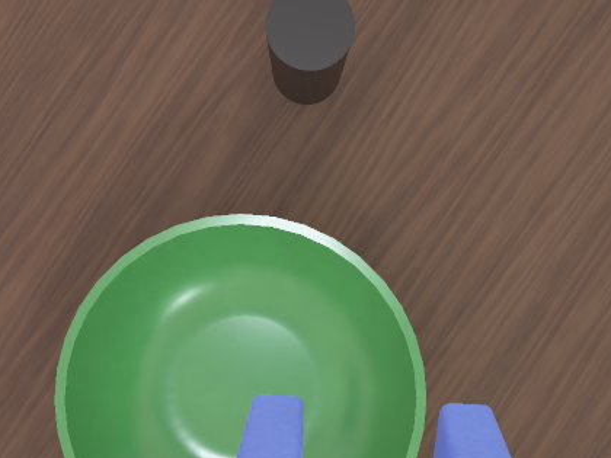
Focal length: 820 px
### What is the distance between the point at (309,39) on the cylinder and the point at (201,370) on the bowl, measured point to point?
Approx. 11.7 centimetres.

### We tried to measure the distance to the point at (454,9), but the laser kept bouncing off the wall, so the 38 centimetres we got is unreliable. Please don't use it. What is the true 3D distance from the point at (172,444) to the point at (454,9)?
Approx. 17 centimetres.

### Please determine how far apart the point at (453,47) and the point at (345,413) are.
Approx. 12.5 centimetres.

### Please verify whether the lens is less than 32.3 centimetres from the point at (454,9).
Yes.

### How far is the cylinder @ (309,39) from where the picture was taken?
Approx. 20.5 centimetres.

